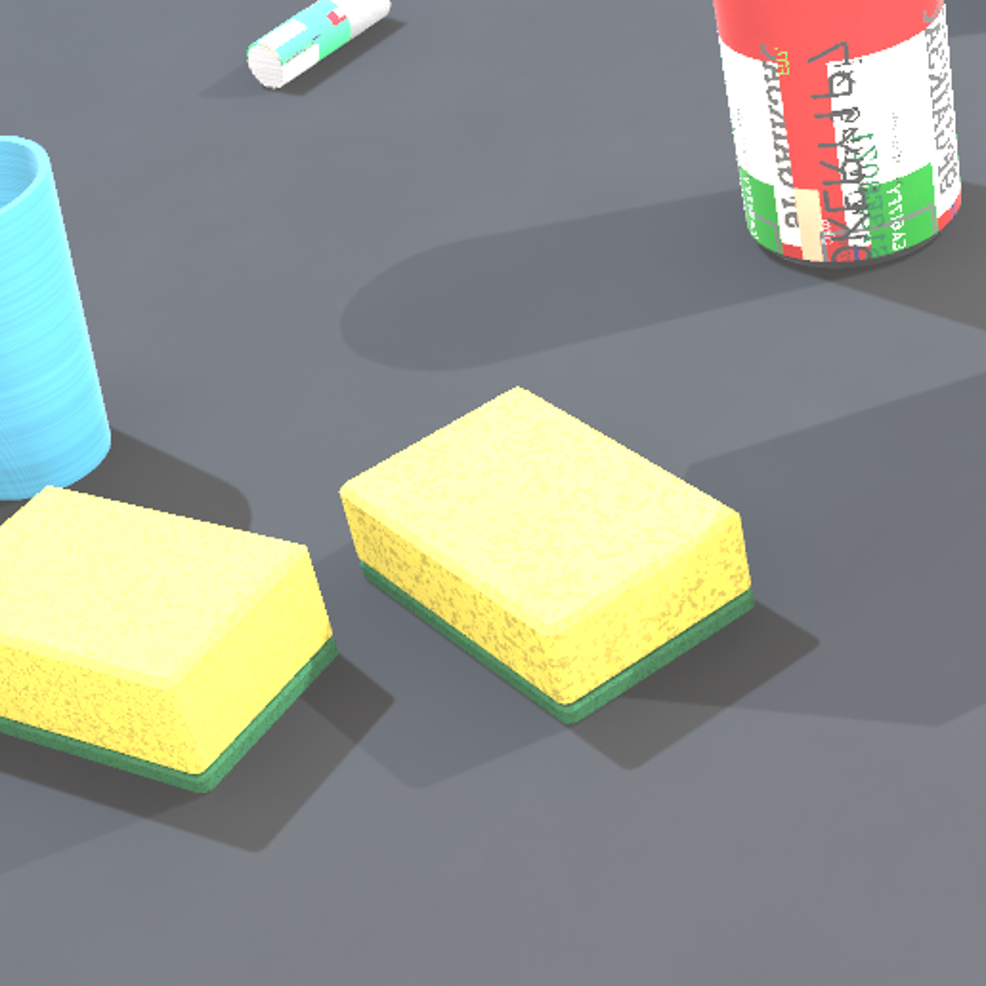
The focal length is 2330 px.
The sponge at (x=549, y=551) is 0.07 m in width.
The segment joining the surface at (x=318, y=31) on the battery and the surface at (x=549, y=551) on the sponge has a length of 0.412 m.
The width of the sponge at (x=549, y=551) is 0.07 m.
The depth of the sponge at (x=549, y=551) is 0.603 m.
